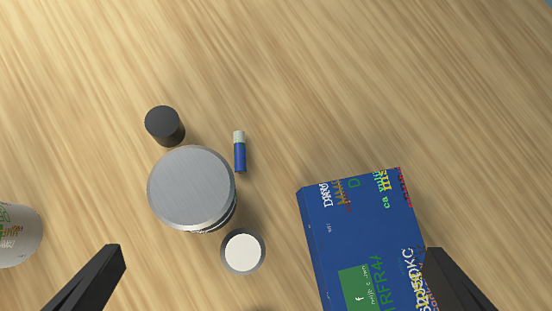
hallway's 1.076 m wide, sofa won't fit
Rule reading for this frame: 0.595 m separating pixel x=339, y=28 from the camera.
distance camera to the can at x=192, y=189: 0.352 m
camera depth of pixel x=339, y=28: 0.595 m
